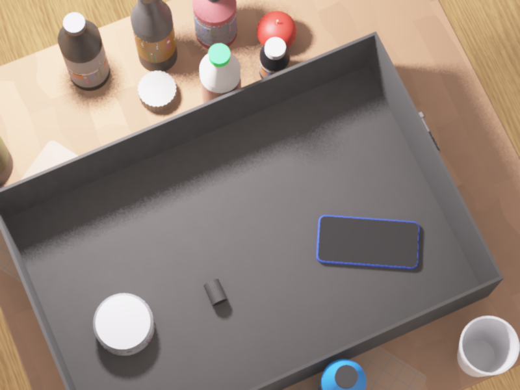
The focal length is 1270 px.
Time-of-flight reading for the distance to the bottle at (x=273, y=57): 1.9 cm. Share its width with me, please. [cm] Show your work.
1.9 cm can't be right, so I'll go by the picture.
Distance ≈ 186.8 cm
Edges: (259, 58), (289, 58)
Size in the image = 289 - 259 = 30 px
Physical size = distance × size in the image / focal length = 186.8 × 30 / 1270 = 4.4 cm
